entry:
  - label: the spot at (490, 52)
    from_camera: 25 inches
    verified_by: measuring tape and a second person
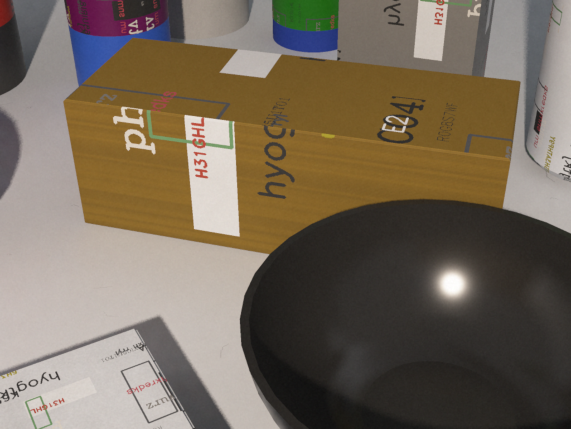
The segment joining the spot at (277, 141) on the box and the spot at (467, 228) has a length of 3.8 inches.
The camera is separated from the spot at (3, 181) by 19.3 inches.
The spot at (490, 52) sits 25 inches from the camera.
